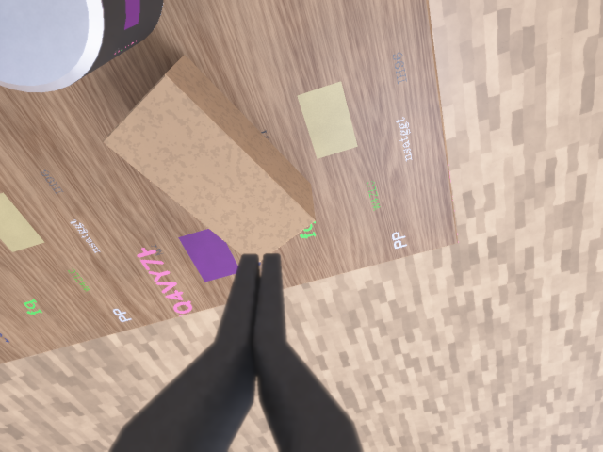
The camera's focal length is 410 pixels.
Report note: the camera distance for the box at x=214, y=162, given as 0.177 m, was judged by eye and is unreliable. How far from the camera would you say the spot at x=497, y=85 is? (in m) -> approximately 0.906 m
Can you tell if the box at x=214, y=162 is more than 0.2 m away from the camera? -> yep
